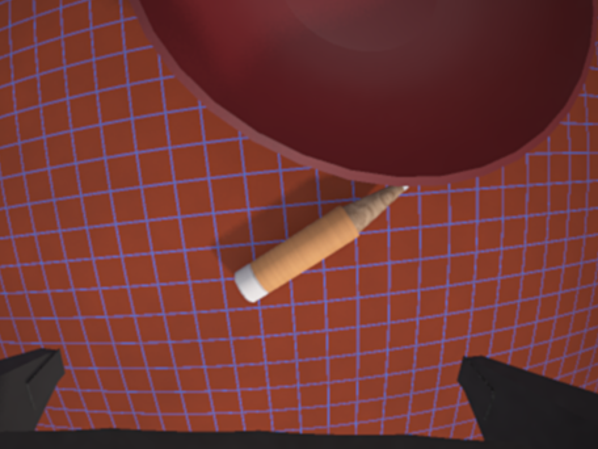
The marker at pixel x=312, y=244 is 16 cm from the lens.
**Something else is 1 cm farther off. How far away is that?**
Going by the figure you gave, it's 17 cm.

